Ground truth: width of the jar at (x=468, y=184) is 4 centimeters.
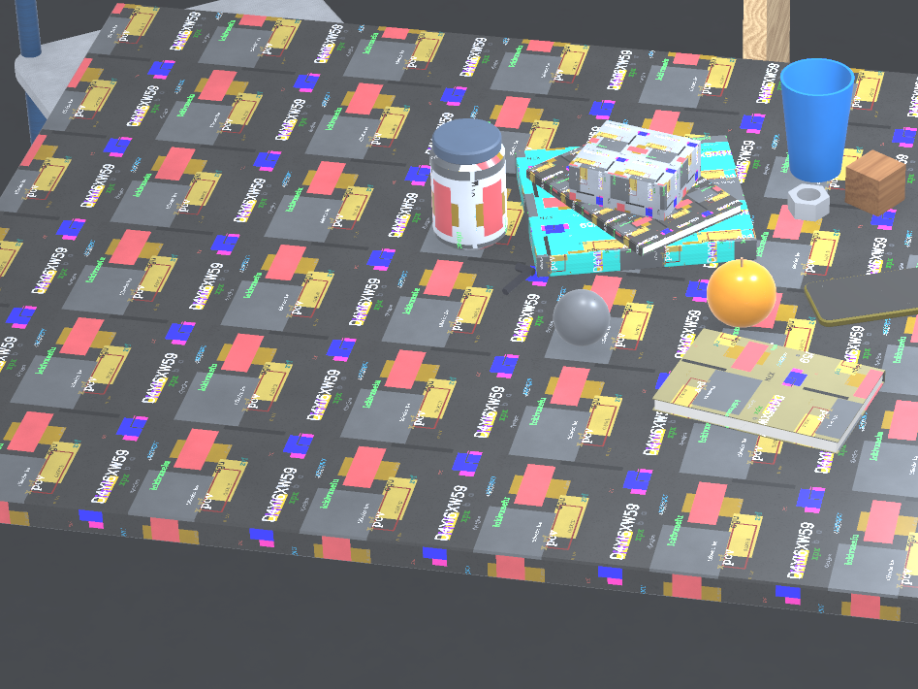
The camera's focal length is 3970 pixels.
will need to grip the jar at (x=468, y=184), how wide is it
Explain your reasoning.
True span = 4.0 cm, as given
There's nothing to calculate: the width is 4.0 cm.
